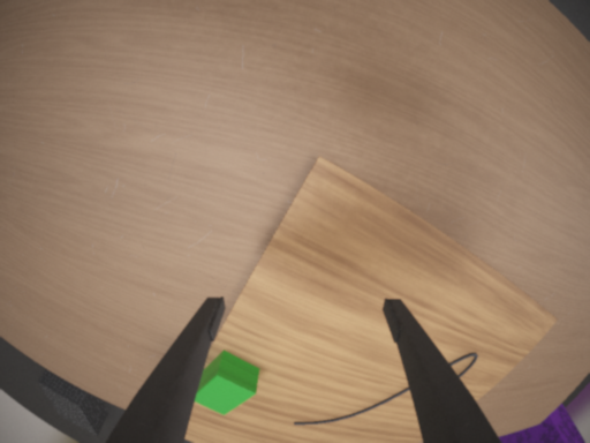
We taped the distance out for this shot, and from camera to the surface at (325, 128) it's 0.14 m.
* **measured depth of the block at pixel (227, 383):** 0.174 m
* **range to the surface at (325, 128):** 0.14 m
